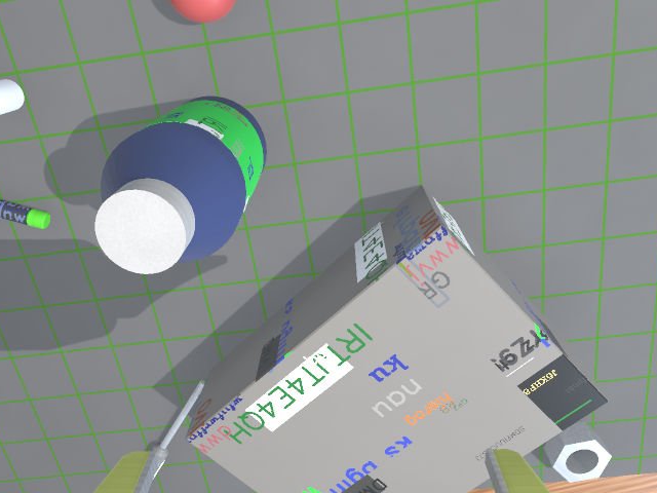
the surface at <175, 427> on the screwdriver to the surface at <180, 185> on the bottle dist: 22 centimeters
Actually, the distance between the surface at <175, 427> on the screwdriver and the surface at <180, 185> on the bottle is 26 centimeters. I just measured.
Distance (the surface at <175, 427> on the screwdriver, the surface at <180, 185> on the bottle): 26 centimeters
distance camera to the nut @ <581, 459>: 43.1 centimeters
